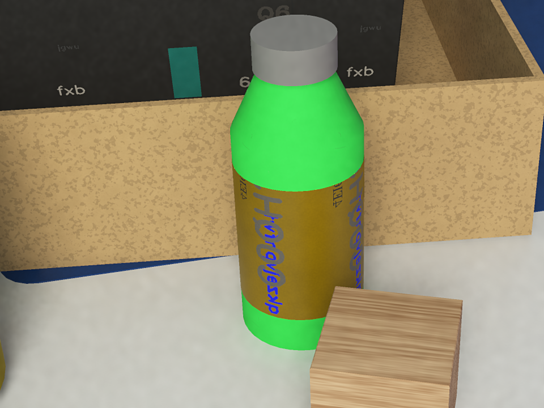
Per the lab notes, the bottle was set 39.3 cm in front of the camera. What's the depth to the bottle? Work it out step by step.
Depth = 39.3 cm, as given
Answer: 39.3 cm
